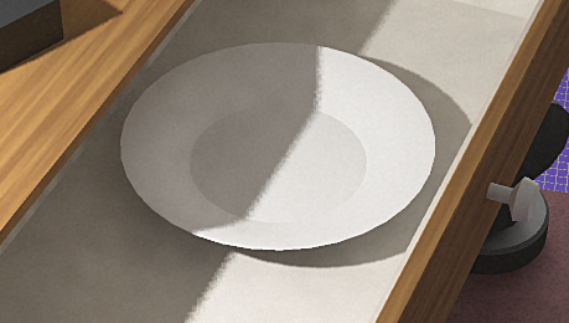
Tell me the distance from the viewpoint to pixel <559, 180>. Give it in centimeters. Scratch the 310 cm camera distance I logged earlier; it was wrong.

289.9 cm.

